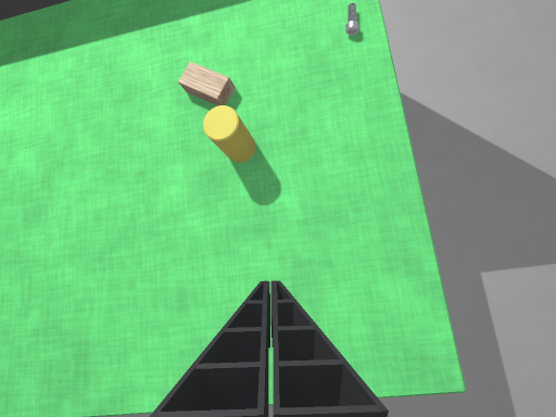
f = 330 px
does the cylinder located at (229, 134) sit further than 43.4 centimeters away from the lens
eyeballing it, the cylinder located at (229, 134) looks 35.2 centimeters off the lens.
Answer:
Nope.
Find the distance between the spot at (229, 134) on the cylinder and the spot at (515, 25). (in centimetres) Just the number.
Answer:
114.6
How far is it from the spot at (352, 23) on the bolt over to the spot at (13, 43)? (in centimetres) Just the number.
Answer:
49.8
